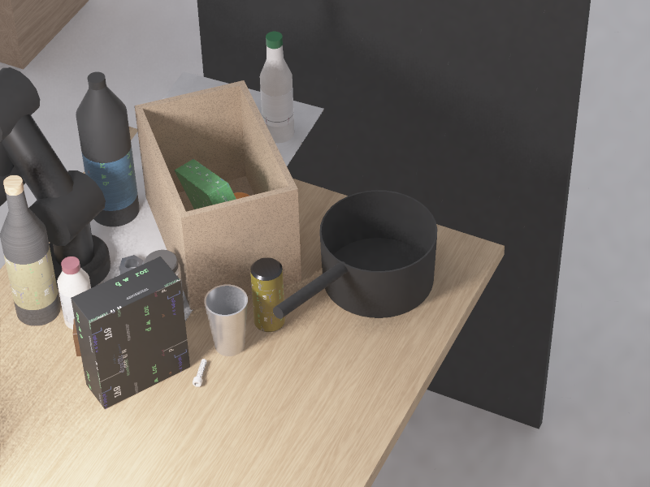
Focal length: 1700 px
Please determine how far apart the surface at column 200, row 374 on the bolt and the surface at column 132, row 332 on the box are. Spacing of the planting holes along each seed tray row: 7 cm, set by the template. Around 17 cm.
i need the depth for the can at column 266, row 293 Somewhere near 281 cm.
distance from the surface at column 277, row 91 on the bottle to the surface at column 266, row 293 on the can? It's about 48 cm.
